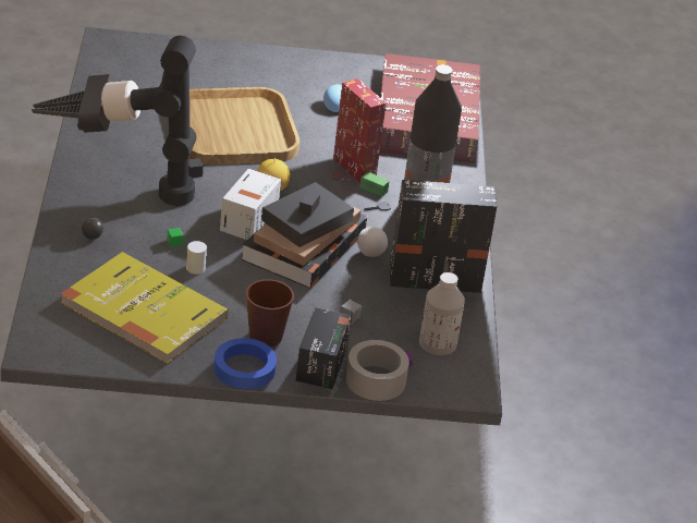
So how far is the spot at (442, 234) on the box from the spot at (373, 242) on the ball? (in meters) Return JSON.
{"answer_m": 0.16}
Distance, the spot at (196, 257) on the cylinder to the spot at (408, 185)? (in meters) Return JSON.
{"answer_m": 0.4}
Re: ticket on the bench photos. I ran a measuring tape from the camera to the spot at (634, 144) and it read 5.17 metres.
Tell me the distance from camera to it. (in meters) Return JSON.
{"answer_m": 5.17}
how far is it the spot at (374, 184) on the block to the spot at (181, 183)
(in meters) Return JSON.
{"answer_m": 0.38}
